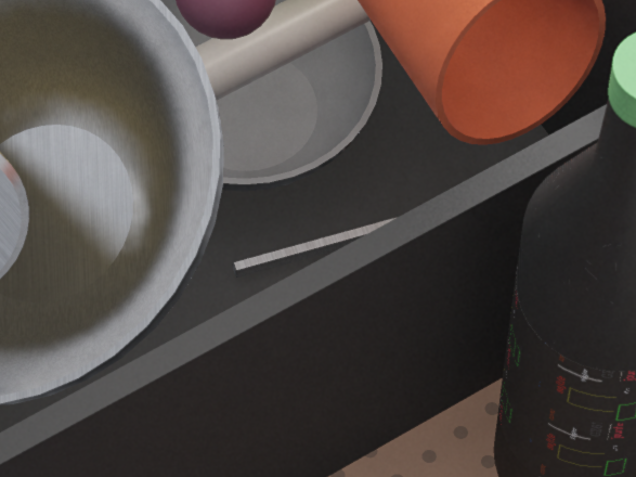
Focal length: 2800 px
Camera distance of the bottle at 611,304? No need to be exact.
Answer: 102 cm.
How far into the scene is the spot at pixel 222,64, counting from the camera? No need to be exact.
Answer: 120 cm.
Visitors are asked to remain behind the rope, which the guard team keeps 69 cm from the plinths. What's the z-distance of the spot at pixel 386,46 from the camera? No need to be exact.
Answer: 130 cm.
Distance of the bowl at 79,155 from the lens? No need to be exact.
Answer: 117 cm.
